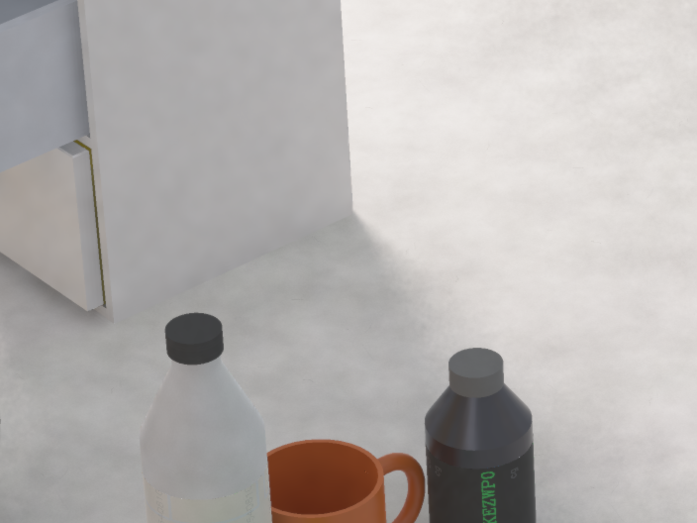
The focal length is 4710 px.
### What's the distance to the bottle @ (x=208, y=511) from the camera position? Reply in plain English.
The depth is 8 feet.

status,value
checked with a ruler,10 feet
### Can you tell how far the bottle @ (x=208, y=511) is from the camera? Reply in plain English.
Depth: 10 feet.

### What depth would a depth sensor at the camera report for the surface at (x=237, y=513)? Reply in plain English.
It's 10 feet away.

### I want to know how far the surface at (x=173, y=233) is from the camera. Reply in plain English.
Depth: 12 feet.

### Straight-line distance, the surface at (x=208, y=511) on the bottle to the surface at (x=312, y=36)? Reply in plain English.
I get 2 feet.

